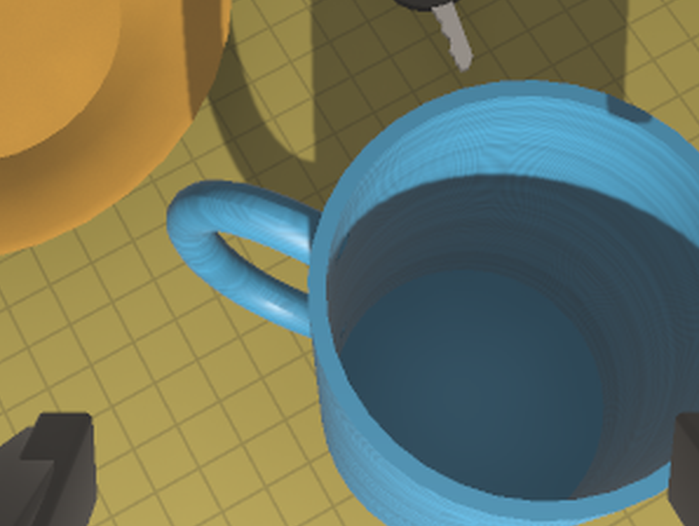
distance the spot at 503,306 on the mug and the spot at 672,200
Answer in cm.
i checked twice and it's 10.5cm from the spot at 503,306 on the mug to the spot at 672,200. 10.5cm.
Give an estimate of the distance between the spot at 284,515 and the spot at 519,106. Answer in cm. ~14.6cm.
